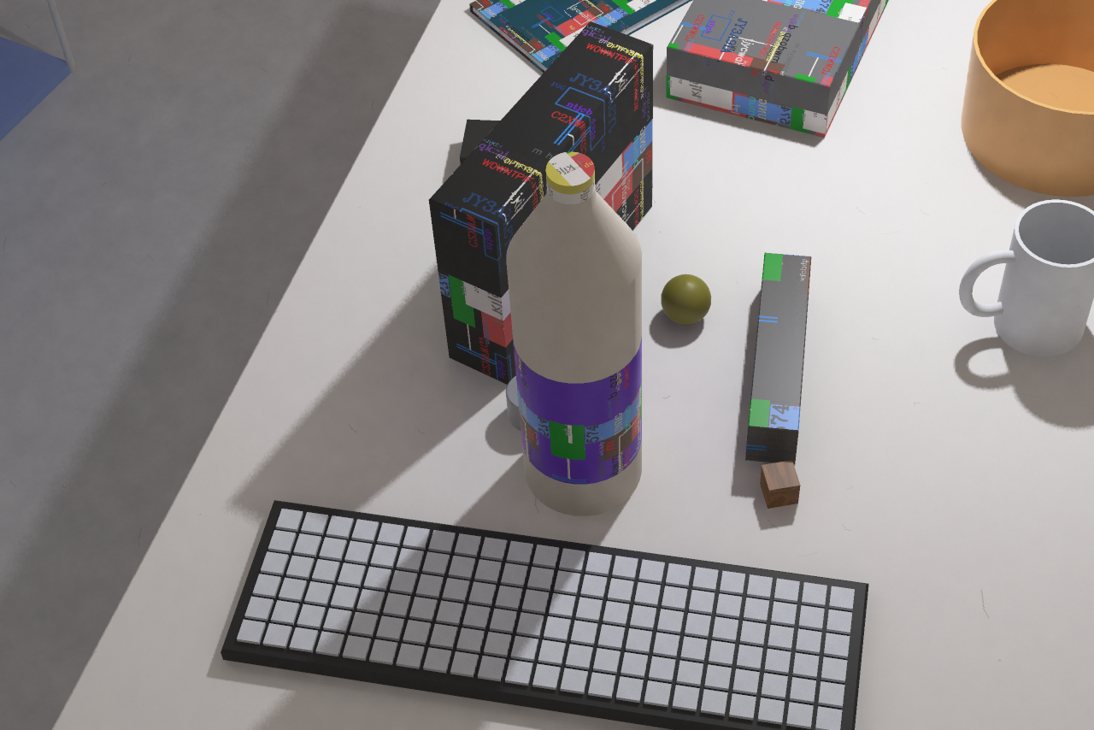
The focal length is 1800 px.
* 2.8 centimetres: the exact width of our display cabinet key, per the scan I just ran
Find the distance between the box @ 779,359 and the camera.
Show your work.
Real size ≈ 3.6 cm
Endpoints: (755, 356), (804, 360)
Size in the image = sqrt((804 - 755)^2 + (360 - 356)^2) = 49 px
Depth = focal length * real size / size in the image = 1800 * 3.6 / 49 = 132.2 cm
